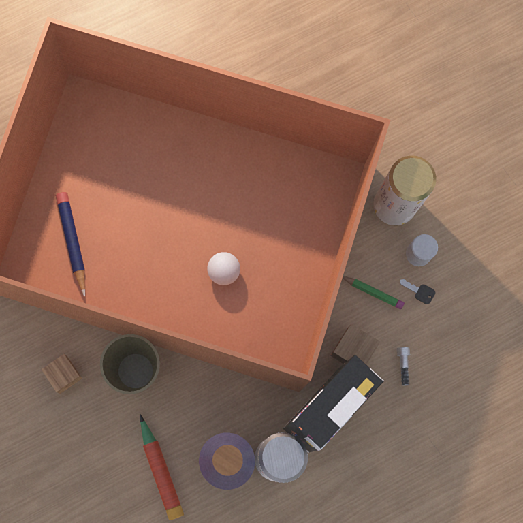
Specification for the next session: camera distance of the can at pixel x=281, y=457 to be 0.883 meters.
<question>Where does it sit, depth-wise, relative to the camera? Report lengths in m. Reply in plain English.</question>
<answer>It's about 1.193 meters away.</answer>
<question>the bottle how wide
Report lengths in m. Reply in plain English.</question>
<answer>Just about 0.058 meters.</answer>
